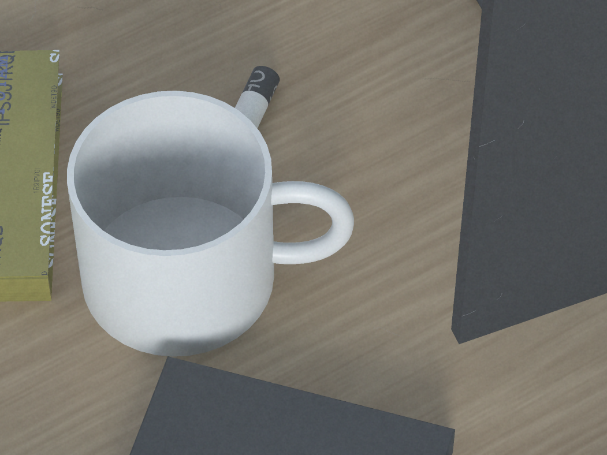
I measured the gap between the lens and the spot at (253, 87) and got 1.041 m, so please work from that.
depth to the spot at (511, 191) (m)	0.813
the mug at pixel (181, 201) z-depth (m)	1.016
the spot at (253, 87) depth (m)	1.041
